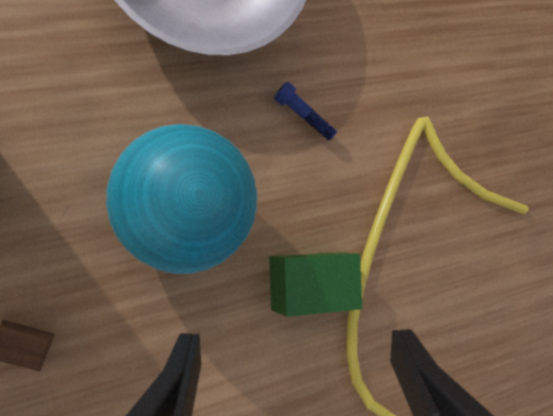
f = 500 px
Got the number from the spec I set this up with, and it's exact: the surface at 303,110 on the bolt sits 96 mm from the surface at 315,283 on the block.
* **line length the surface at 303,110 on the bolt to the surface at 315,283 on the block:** 96 mm
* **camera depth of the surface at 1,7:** 238 mm
